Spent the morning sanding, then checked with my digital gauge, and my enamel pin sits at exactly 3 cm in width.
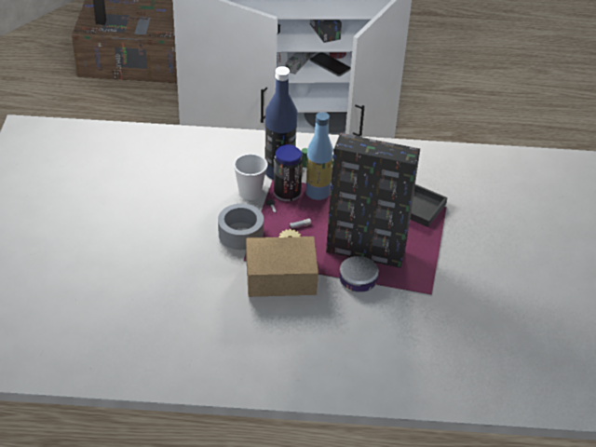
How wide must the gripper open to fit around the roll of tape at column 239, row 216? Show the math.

Depth ≈ 237.7 cm
Edge pixels: (218, 226), (263, 226)
Size in pixels = 263 - 218 = 45 px
Focal length ≈ 1050 px
Actual size = depth × size in pixels / focal length = 237.7 × 45 / 1050 = 10.2 cm
